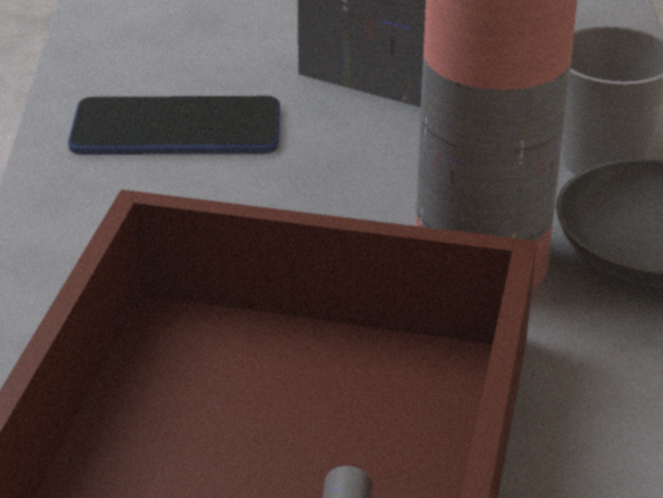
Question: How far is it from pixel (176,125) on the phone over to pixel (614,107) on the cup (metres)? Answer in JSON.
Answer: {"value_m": 0.325}

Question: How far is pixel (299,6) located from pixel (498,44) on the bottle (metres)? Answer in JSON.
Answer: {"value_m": 0.344}

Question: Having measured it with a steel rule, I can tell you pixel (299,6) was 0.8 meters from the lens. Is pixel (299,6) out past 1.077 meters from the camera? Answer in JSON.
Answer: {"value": false}

